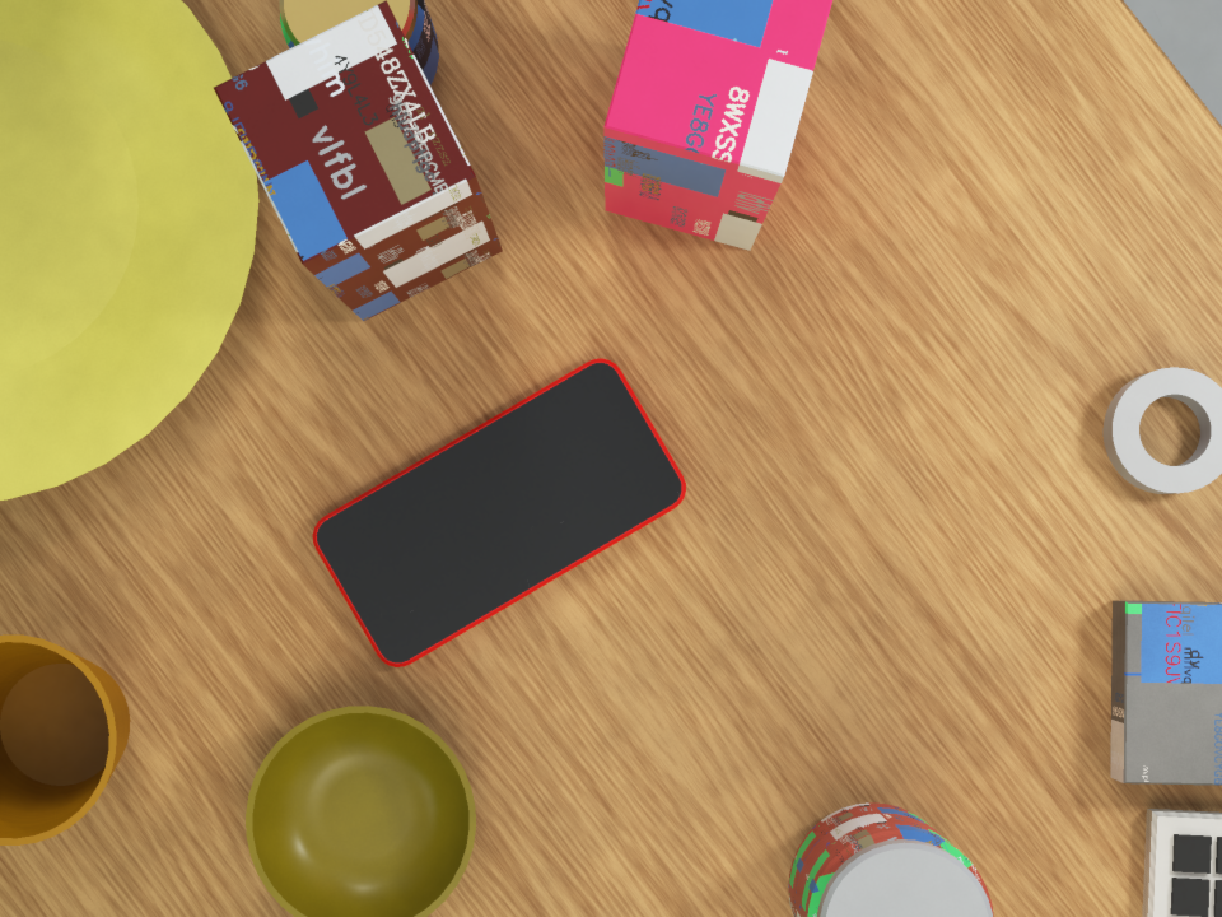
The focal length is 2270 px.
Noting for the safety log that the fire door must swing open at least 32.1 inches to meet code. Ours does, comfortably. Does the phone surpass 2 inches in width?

Yes

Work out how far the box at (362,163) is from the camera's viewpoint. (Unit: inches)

32.3 inches

